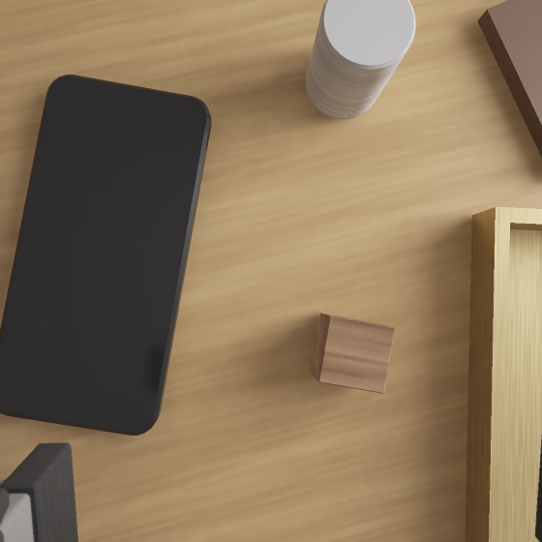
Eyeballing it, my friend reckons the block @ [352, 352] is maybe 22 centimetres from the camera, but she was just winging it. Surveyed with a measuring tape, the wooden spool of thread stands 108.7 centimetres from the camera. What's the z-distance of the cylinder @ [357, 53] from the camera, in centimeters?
16.1 centimeters
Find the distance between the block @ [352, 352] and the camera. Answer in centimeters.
18 centimeters
